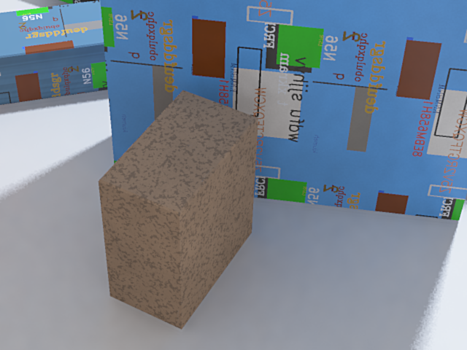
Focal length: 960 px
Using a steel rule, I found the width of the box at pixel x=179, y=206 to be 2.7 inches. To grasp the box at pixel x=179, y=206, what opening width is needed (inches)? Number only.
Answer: 2.7
